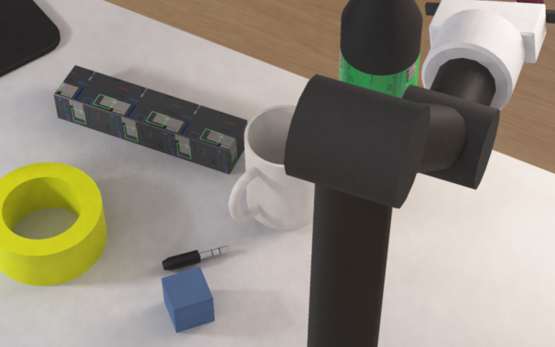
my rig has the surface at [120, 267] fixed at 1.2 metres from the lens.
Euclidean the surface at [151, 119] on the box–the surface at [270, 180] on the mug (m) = 0.15
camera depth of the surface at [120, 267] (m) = 1.2
